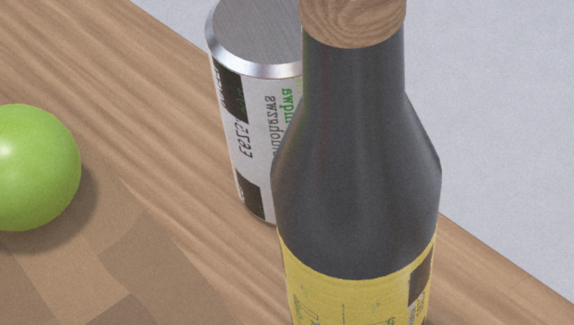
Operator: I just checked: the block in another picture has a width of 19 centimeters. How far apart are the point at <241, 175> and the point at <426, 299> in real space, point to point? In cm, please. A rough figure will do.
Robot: 13 centimeters
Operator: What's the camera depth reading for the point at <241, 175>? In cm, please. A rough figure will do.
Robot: Around 43 centimeters.
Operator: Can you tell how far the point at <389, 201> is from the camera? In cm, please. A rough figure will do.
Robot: Maybe 27 centimeters.
